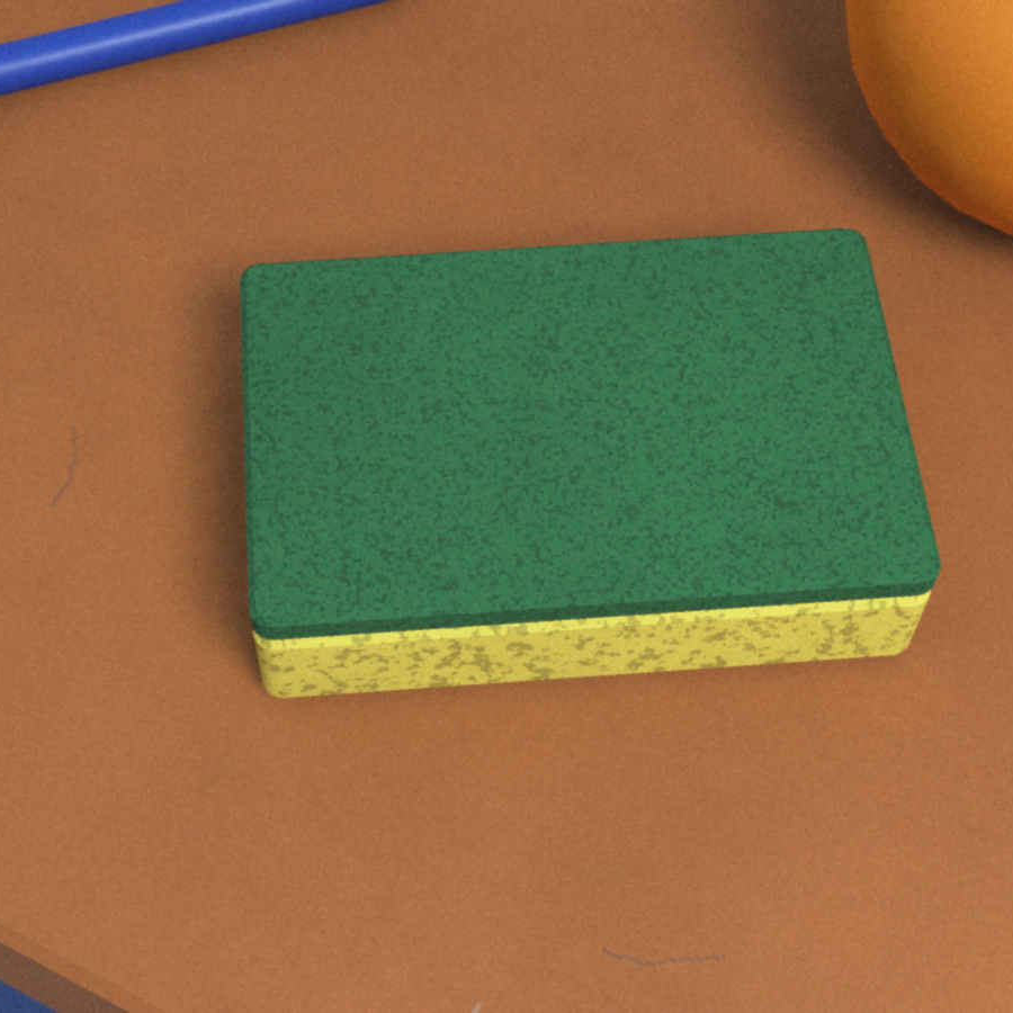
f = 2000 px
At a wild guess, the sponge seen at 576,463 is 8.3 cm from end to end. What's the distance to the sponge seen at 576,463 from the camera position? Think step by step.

Real span ≈ 9.6 cm
Endpoints: (245, 482), (910, 436)
Span in the image = sqrt((910 - 245)^2 + (482 - 436)^2) = 667 px
Depth = focal length * real span / span in the image = 2000 * 9.6 / 667 = 28.8 cm
